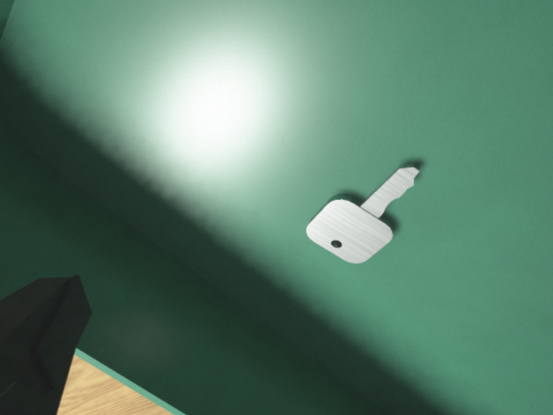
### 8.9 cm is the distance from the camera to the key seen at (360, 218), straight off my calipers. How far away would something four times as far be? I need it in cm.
35.6 cm.

